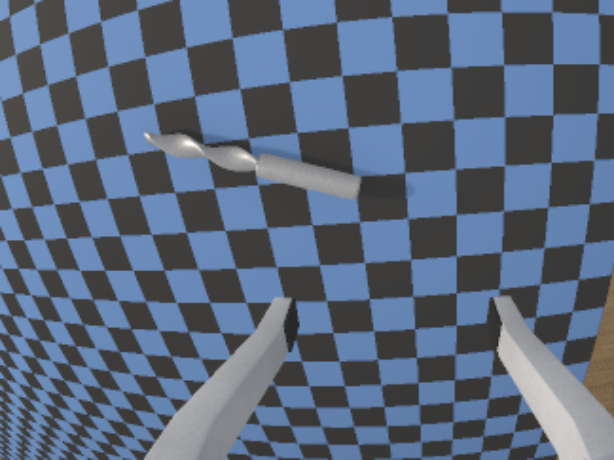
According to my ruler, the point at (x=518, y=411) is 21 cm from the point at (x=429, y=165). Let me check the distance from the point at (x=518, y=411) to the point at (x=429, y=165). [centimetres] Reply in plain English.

The answer is 21 centimetres.

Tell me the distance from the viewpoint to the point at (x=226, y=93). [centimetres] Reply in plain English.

That's 19.9 centimetres.

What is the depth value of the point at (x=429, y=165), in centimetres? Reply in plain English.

The camera is 19.8 centimetres from the point at (x=429, y=165).

